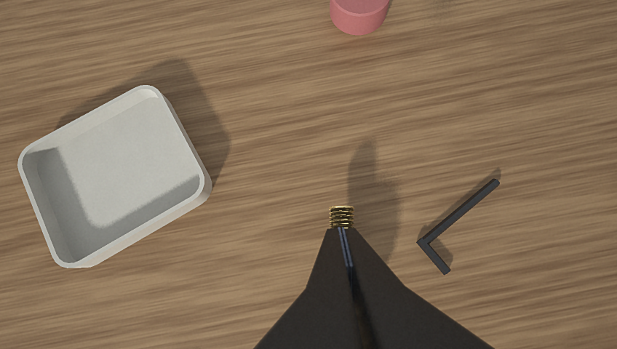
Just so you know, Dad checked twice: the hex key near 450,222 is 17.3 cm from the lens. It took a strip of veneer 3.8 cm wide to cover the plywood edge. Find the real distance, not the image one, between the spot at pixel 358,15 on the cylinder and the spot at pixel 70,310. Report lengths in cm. About 20.8 cm
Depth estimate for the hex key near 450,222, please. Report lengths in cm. 17.3 cm
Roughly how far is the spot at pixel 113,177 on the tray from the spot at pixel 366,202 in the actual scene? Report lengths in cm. About 13.3 cm
